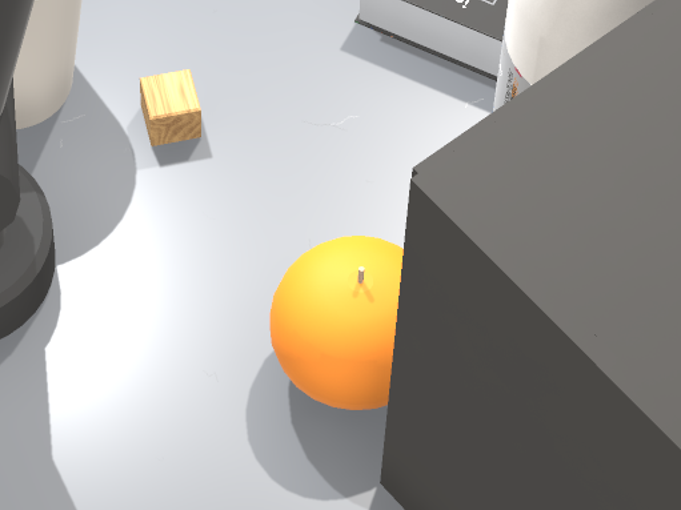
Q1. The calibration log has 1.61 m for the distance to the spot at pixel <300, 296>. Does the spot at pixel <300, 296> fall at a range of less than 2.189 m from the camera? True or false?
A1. True

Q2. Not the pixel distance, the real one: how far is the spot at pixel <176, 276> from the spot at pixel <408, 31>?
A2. 0.223 m

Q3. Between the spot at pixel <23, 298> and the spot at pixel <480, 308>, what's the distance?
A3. 0.368 m

